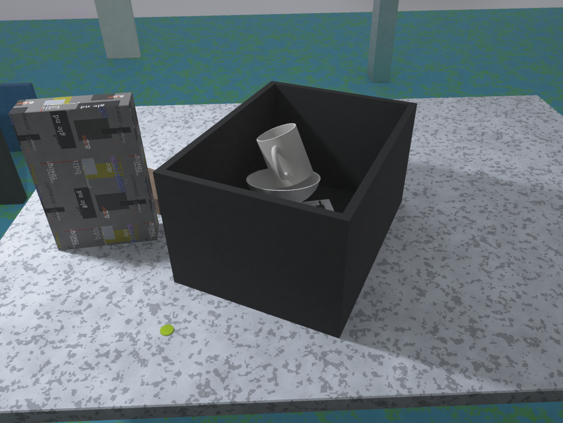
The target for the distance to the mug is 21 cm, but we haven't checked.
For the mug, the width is 7.3 cm.
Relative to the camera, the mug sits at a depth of 84.6 cm.
